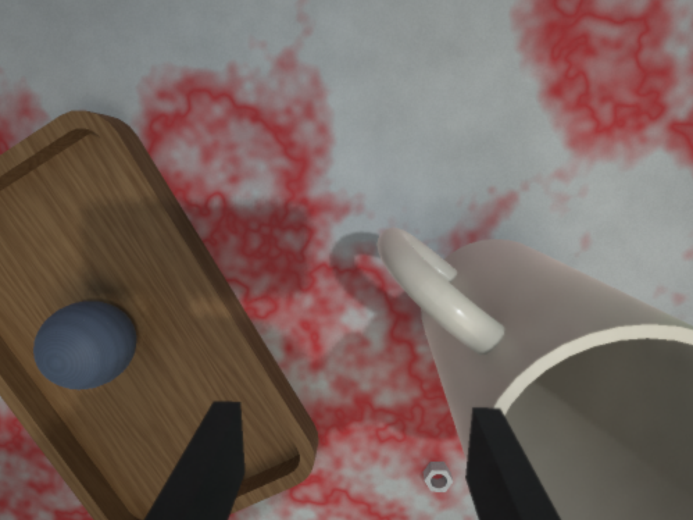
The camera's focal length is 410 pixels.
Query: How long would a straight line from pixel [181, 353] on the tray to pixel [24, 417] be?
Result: 8.5 cm
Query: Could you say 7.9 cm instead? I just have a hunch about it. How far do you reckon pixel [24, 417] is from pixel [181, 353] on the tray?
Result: Looks like 8.5 cm.
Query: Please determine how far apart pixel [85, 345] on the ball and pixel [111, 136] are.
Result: I get 8.9 cm.
